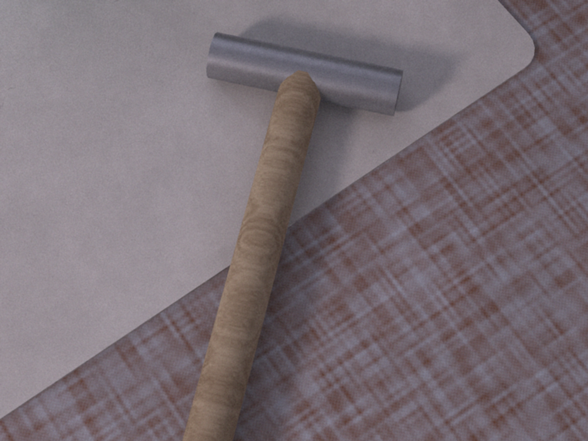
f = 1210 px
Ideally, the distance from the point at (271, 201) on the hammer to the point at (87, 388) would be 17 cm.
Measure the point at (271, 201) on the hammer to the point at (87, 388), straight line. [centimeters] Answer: 14 cm
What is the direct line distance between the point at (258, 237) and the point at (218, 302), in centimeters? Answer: 4.5 cm
